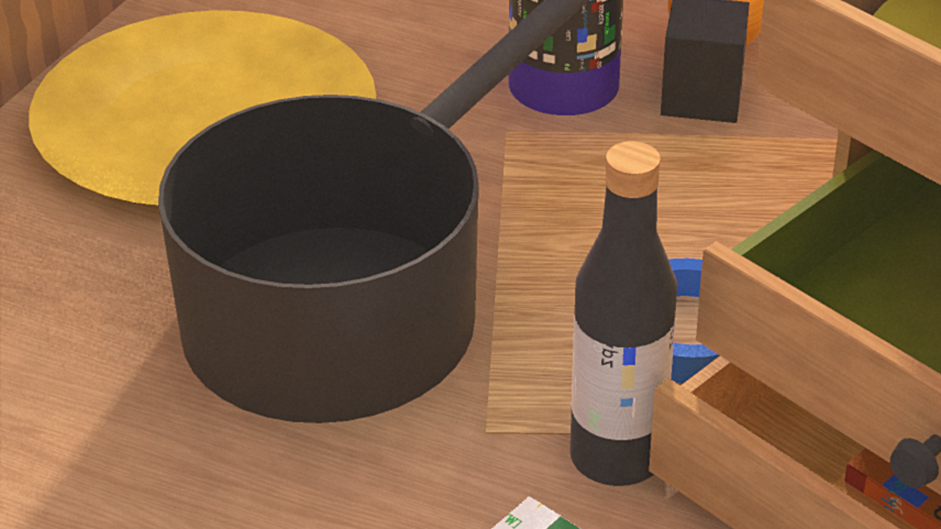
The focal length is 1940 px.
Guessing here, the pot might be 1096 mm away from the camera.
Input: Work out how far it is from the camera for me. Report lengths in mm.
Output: 1374 mm
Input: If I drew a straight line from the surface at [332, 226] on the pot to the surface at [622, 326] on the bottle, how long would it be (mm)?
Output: 338 mm
